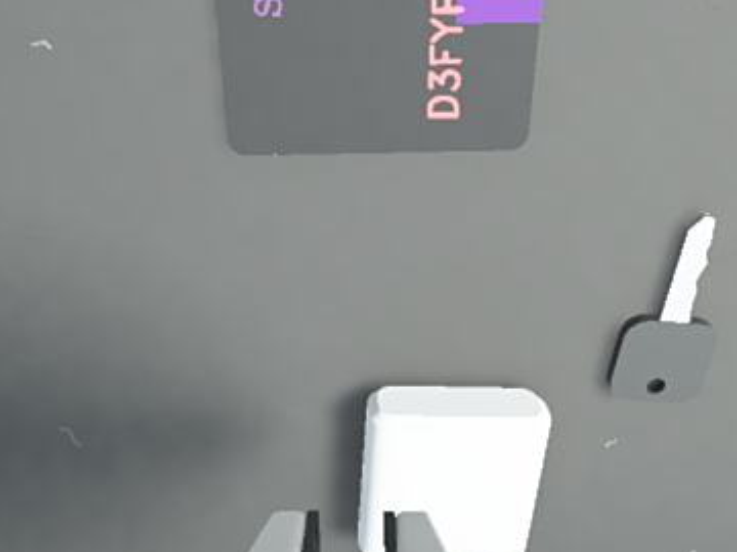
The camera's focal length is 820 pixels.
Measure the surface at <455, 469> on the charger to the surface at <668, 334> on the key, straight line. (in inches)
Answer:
About 2 in, straight-line.
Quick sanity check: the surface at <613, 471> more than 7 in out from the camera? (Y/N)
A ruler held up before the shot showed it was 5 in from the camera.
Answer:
N
